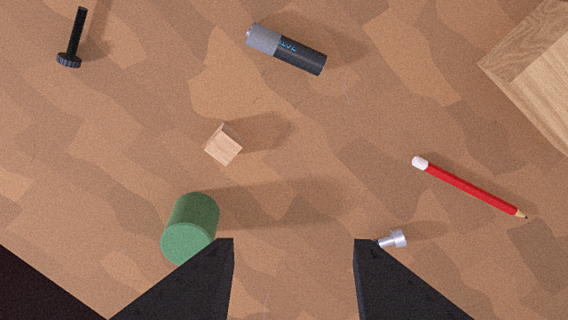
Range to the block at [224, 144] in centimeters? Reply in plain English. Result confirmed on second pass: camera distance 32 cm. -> In camera coordinates, the block at [224, 144] has a depth of 32 cm.
